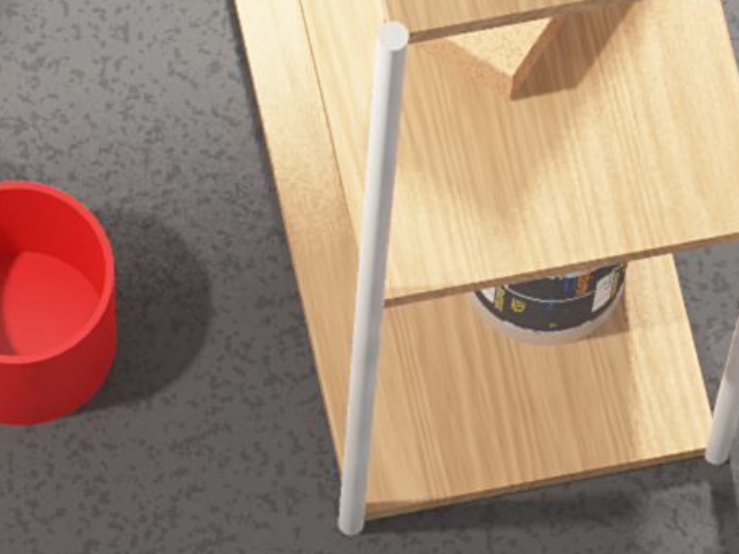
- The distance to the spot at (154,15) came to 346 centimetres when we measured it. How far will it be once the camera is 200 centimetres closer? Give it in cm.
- 146 centimetres
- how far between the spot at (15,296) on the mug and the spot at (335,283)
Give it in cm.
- about 18 centimetres
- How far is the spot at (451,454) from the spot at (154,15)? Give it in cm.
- about 32 centimetres
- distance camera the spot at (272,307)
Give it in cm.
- about 340 centimetres
